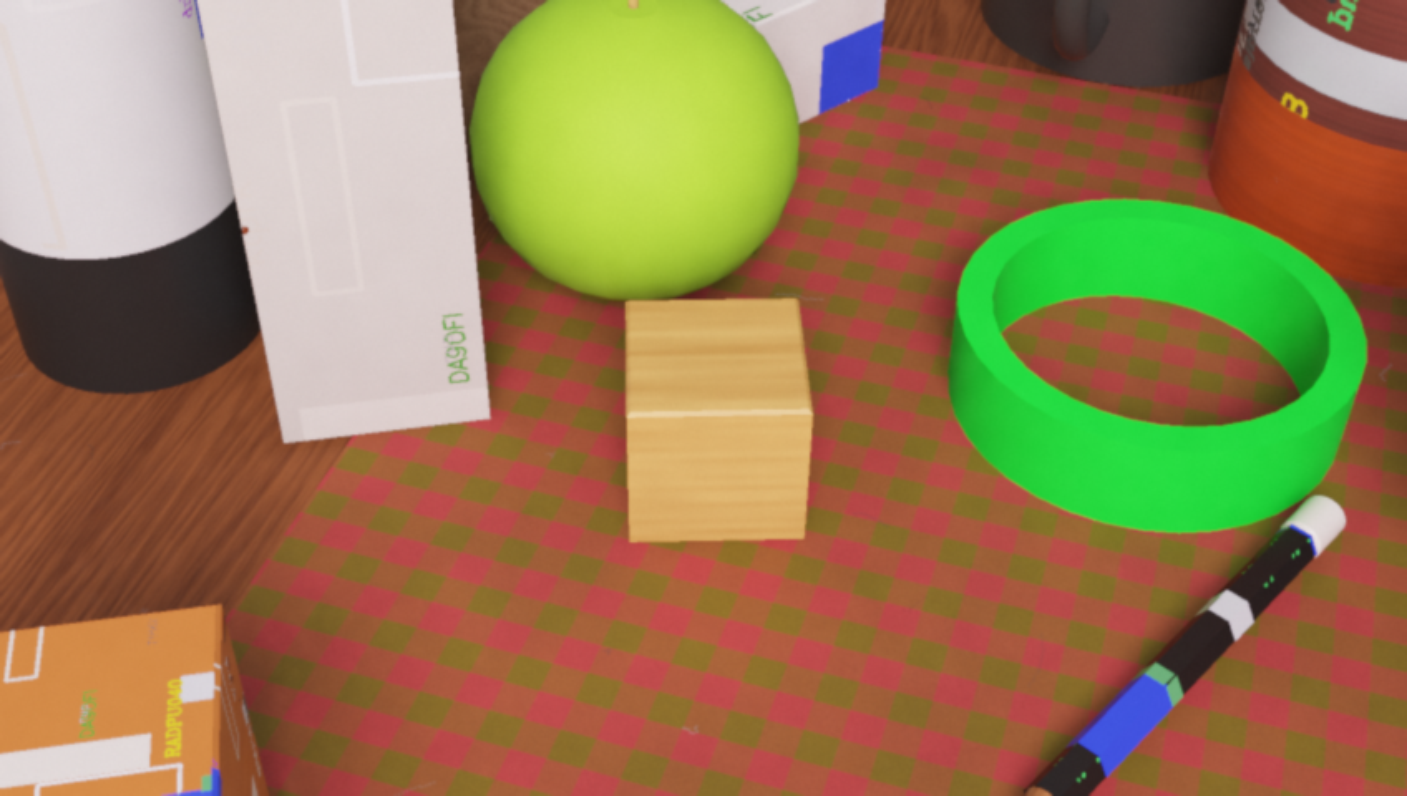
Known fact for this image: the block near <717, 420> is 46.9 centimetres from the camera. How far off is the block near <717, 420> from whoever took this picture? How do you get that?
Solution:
Depth = 46.9 cm (from the question)
So the depth is 46.9 cm.
